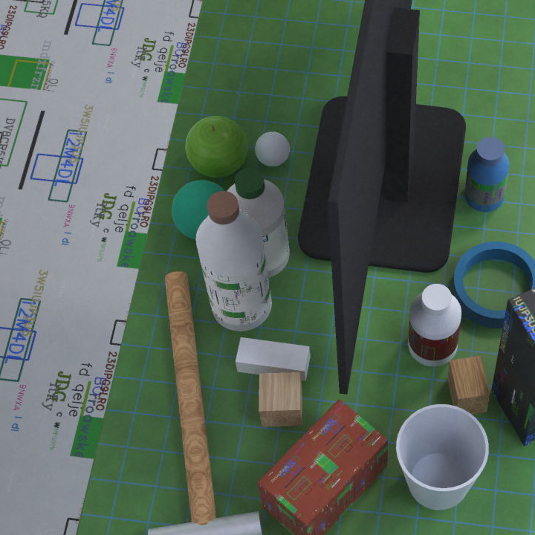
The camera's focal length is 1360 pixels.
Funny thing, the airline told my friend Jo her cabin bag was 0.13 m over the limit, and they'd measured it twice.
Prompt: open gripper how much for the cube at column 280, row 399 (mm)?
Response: 43

